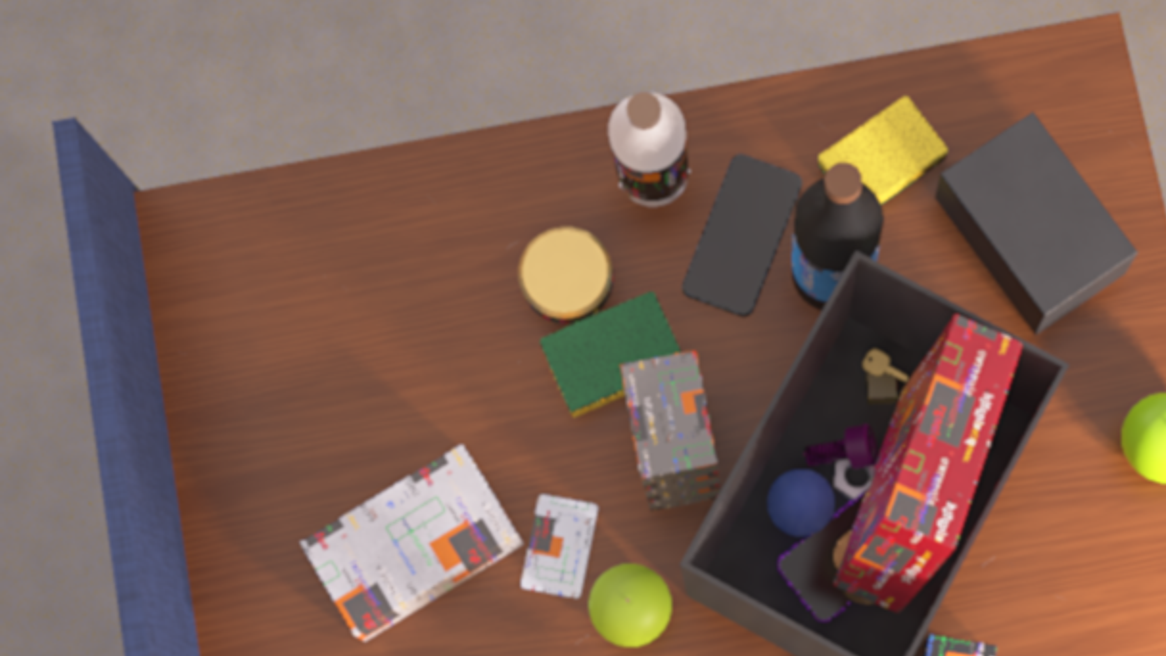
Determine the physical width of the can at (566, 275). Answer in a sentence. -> The can at (566, 275) measures 0.09 meters across.
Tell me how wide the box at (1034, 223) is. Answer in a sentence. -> The physical width of the box at (1034, 223) comes out to 0.11 meters.
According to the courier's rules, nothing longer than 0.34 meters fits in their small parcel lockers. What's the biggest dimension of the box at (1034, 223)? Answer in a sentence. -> The longest visible dimension of the box at (1034, 223) is 0.17 meters.
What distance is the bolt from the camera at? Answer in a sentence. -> The depth of the bolt is 2.14 meters.
